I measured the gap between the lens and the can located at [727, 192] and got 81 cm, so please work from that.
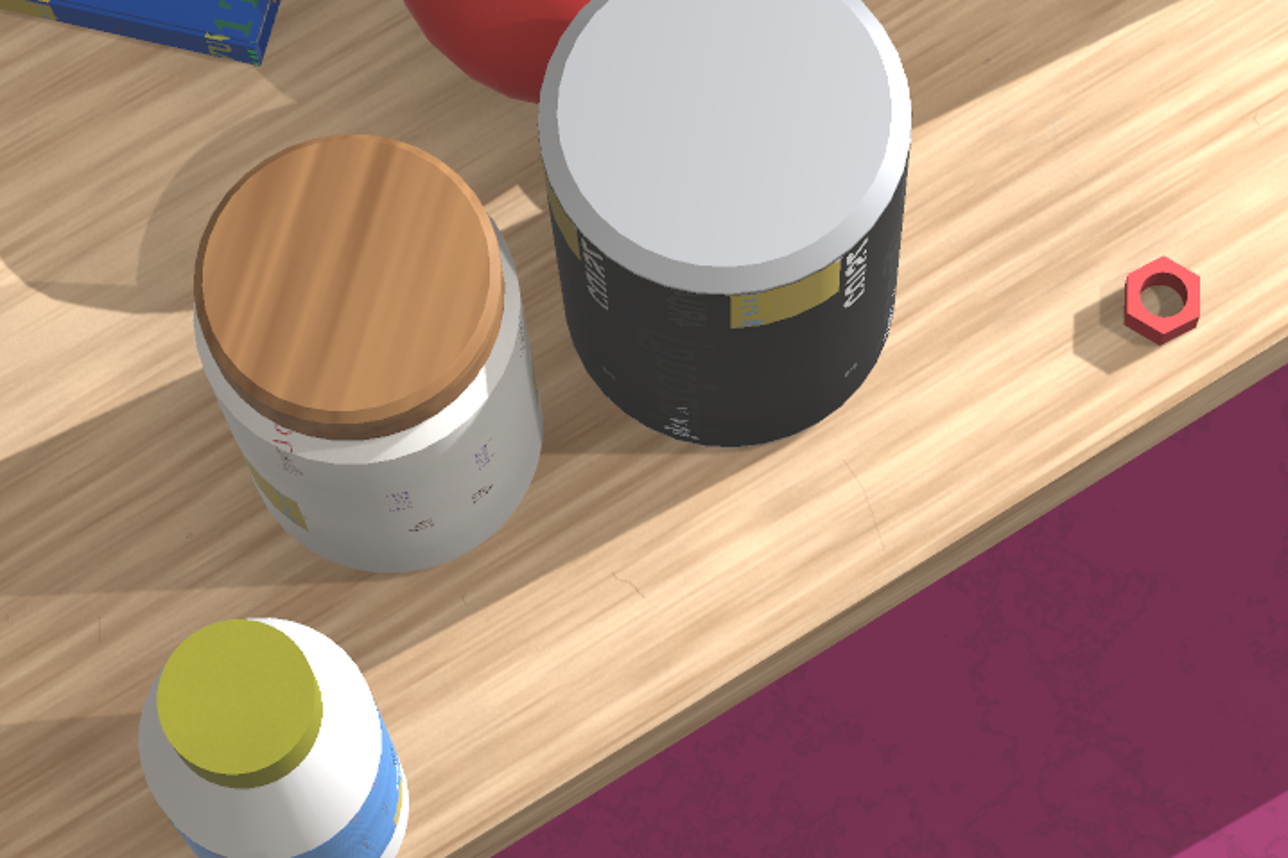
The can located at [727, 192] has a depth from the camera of 81 cm.
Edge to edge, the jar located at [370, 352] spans 7 cm.
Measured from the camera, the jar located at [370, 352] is 80 cm away.
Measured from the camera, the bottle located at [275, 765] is 78 cm away.
